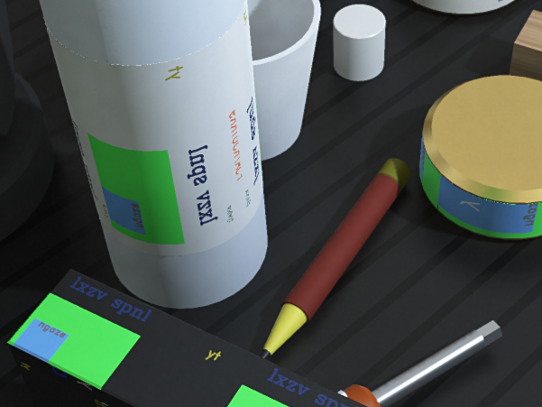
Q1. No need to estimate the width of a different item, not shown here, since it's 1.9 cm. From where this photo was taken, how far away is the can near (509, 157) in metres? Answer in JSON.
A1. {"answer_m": 0.493}

